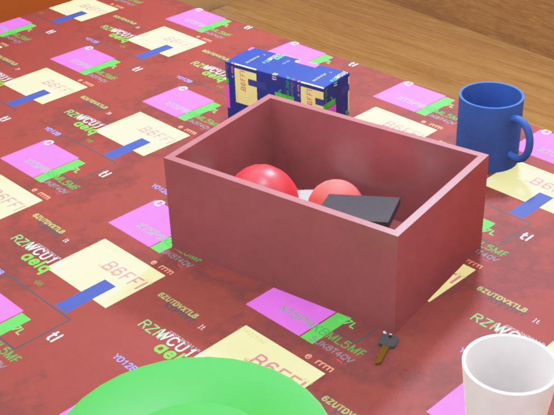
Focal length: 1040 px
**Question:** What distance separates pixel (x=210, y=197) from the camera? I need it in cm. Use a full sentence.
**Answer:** The depth of pixel (x=210, y=197) is 114.2 centimetres.

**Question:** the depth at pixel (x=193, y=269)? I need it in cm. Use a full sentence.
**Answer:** Seen from the camera, pixel (x=193, y=269) lies at a depth of 118 centimetres.

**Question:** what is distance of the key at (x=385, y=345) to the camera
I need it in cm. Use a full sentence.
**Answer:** The z-distance from the camera to the key at (x=385, y=345) is 104.8 centimetres.

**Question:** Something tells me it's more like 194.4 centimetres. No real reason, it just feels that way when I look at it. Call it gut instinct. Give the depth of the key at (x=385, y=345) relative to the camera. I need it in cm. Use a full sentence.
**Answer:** The z-distance from the camera to the key at (x=385, y=345) is 104.8 centimetres.

